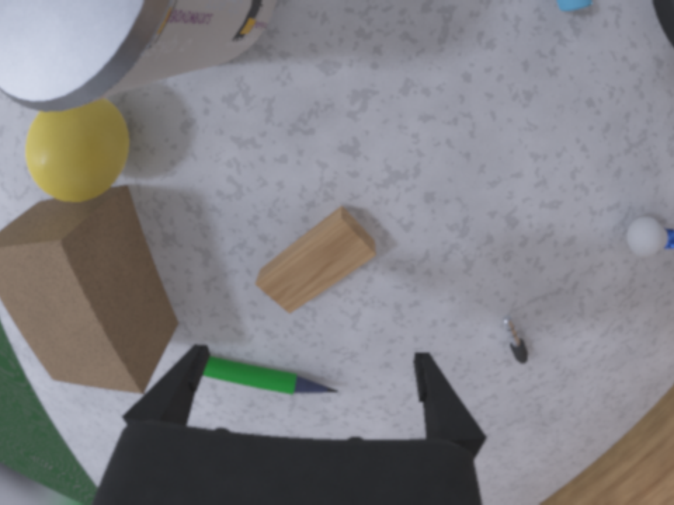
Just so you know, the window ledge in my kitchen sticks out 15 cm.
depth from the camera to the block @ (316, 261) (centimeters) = 20.2
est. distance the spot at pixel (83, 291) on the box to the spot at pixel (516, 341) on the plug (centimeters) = 26.4
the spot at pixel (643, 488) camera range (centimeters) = 33.5
